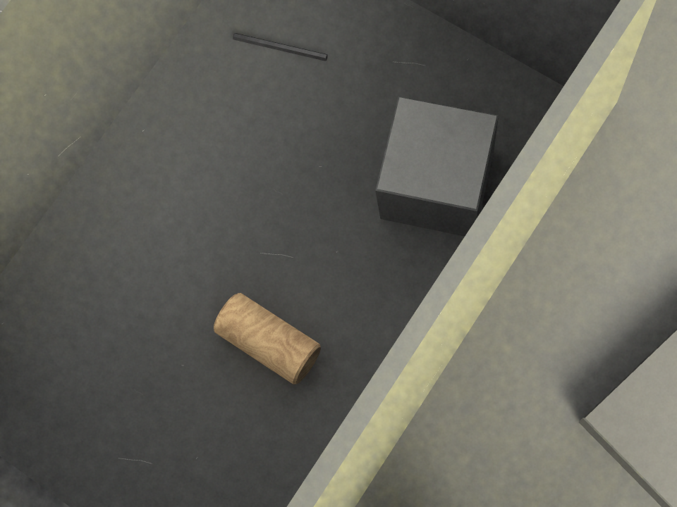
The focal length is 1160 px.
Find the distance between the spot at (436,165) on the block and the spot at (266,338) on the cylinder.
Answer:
13.2 centimetres.
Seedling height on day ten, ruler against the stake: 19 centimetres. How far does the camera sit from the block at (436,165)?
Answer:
62.4 centimetres.
